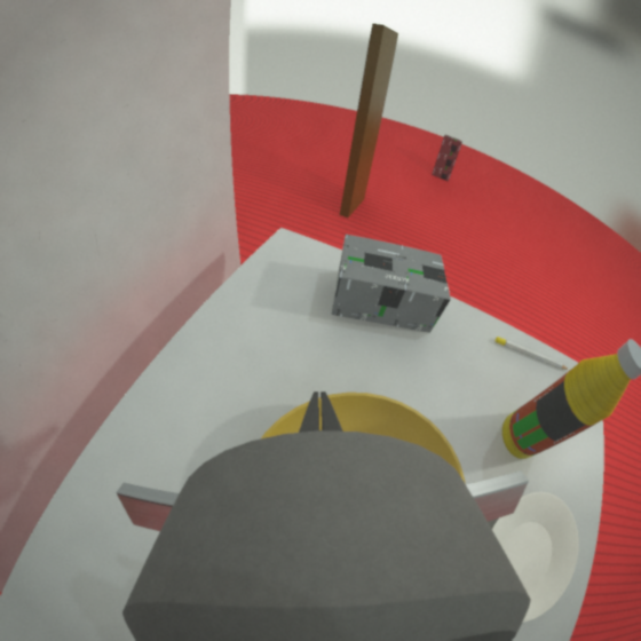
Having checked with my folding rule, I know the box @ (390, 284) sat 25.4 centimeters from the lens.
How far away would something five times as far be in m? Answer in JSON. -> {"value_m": 1.27}
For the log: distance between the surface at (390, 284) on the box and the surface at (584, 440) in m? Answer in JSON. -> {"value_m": 0.29}
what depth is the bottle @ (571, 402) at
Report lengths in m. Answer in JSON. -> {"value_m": 0.153}
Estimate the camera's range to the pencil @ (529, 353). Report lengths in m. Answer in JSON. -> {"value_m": 0.284}
